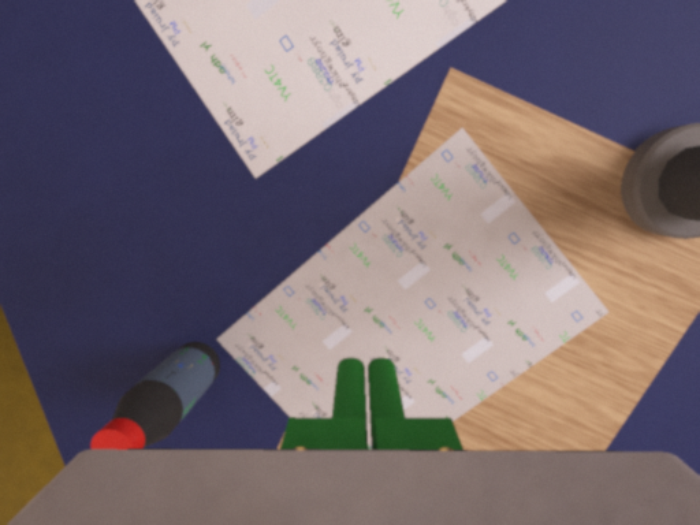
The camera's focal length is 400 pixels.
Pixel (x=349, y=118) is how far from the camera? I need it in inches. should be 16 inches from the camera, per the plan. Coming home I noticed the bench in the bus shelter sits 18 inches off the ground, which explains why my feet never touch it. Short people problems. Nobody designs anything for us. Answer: 13.3
